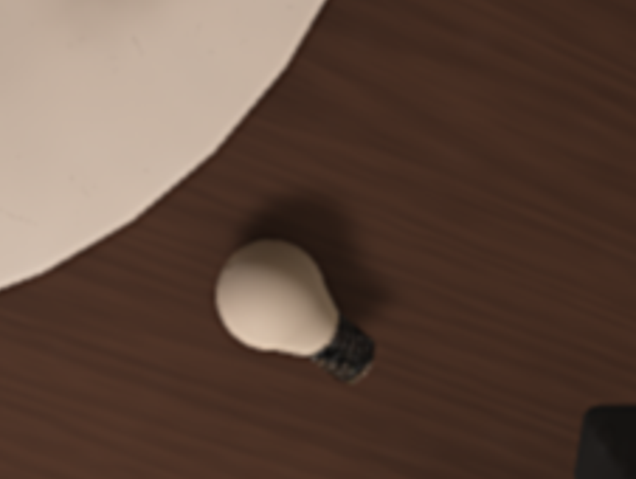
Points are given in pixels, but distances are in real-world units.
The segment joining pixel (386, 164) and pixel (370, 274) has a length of 3 cm.
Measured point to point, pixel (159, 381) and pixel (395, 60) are 9 cm apart.
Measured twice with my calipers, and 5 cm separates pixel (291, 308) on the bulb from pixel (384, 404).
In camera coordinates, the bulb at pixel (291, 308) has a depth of 18 cm.
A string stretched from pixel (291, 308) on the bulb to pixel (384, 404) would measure 5 cm.
